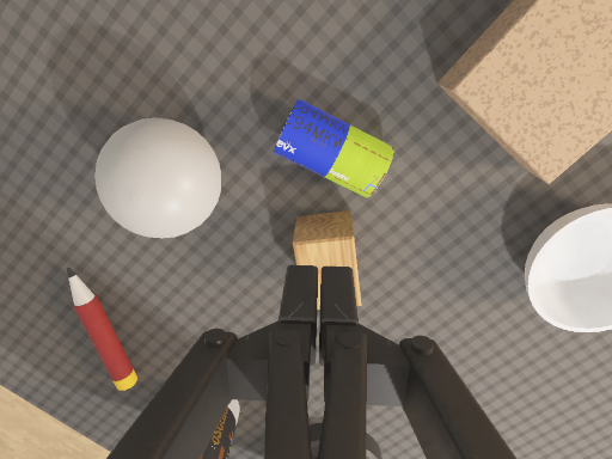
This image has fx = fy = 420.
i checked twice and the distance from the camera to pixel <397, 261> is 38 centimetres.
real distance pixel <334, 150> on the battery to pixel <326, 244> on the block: 7 centimetres
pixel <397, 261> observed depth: 38 centimetres
